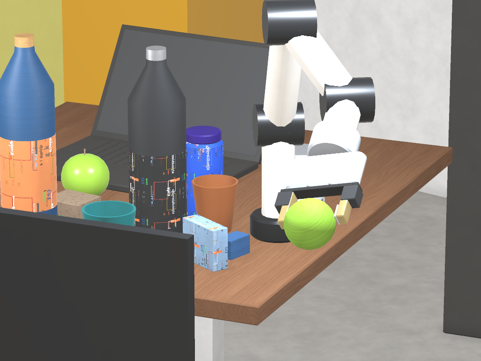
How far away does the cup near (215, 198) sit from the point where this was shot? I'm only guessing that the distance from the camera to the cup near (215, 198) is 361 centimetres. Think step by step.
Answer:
True size ≈ 6.3 cm
Opposite edges: (194, 199), (234, 205)
Apparent size = √((234 - 194)² + (205 - 199)²) = 40 px
Focal length ≈ 2240 px
Distance from the camera = focal length · true size / apparent size = 2240 · 6.3 / 40 = 352.8 cm
